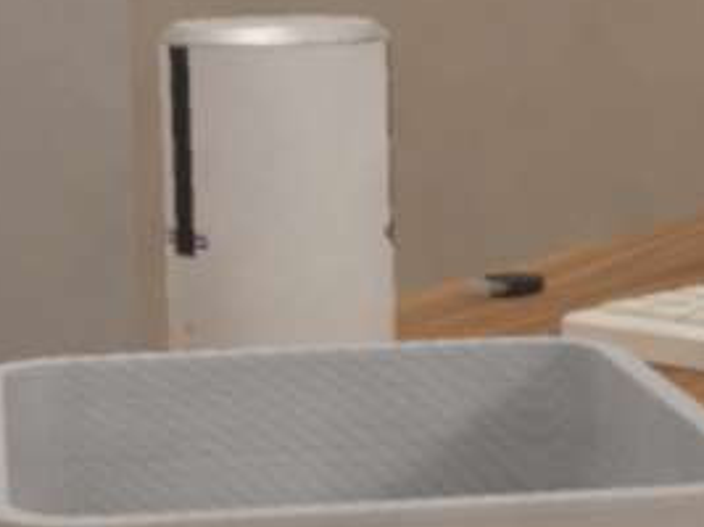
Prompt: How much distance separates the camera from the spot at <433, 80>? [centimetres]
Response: about 441.4 centimeters

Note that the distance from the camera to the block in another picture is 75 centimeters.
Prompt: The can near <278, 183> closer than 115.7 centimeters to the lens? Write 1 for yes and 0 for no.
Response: 1

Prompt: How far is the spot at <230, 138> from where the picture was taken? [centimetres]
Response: about 77.1 centimeters

